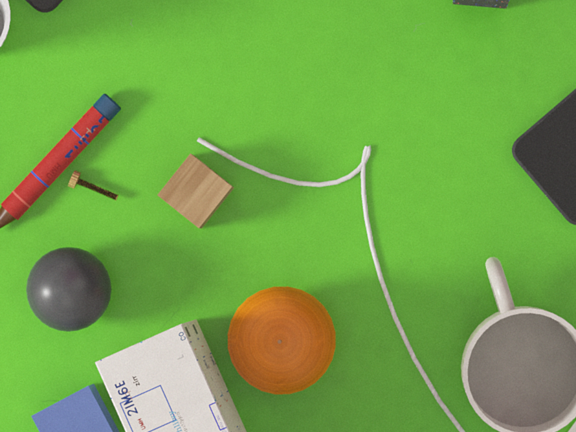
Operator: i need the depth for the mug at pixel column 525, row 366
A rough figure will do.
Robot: 2.6m
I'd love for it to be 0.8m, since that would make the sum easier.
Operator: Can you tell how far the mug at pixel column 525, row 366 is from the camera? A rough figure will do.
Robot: 2.6m
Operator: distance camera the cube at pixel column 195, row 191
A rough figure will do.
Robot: 2.6m
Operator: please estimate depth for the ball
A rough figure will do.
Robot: 2.5m
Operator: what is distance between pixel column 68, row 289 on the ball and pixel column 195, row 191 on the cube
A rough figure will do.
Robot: 0.1m
